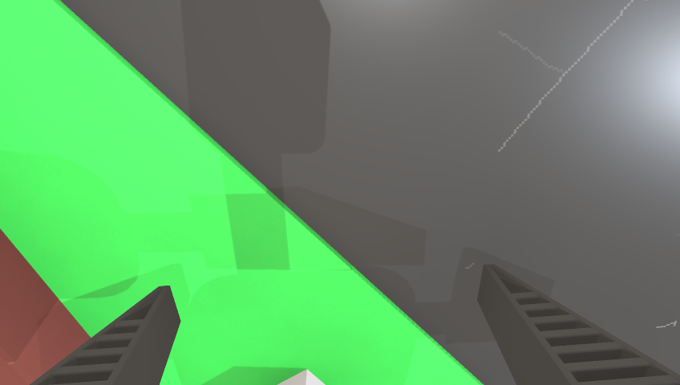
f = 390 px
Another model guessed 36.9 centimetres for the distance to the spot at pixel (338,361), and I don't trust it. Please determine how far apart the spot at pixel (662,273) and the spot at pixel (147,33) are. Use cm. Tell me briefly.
Roughly 19.4 centimetres.

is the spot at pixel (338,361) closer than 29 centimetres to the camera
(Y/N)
Y

